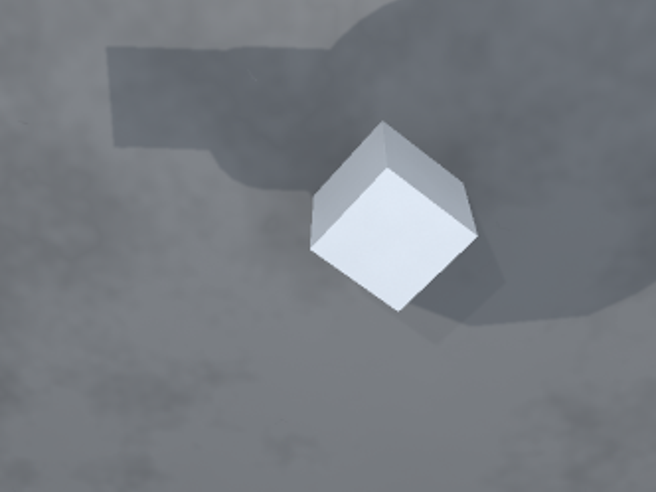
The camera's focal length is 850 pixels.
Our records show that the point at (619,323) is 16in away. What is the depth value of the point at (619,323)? 16in
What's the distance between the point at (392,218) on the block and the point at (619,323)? roughly 5.7in
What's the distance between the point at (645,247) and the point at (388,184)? roughly 5.4in
